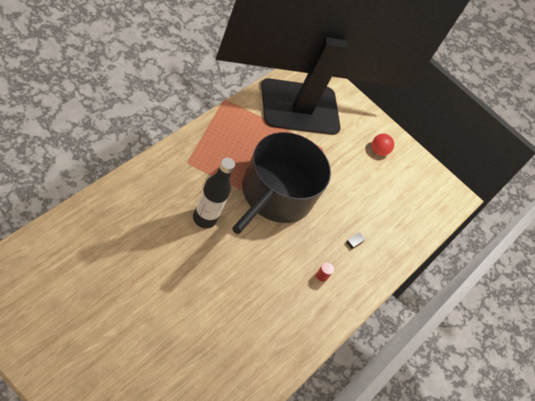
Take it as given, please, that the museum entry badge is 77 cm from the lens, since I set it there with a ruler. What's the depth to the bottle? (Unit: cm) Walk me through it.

Actual size ~ 5.8 cm
Edge pixels: (204, 188), (227, 197)
Size in pixels = sqrt((227 - 204)**2 + (197 - 188)**2) = 25 px
Focal length ~ 790 px
Distance from the camera = focal length * actual size / size in pixels = 790 * 5.8 / 25 = 183.3 cm
